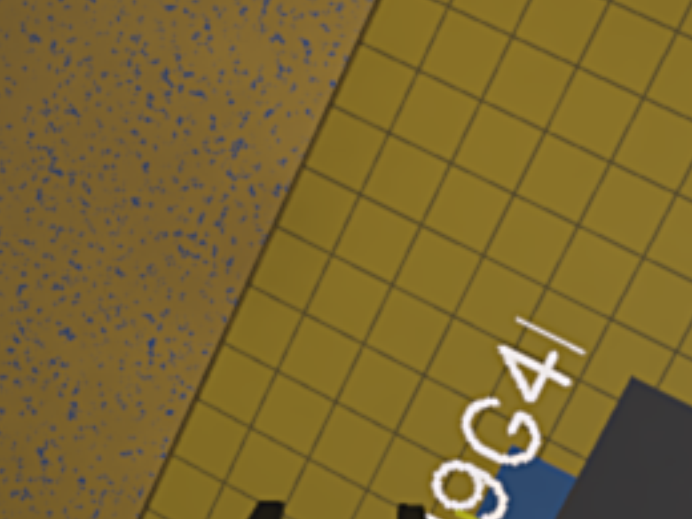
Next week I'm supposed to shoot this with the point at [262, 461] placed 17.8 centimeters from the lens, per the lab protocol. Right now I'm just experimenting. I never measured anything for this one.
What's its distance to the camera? That's 20.8 centimeters.
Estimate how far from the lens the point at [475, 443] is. Roughly 19.5 centimeters from the viewpoint.
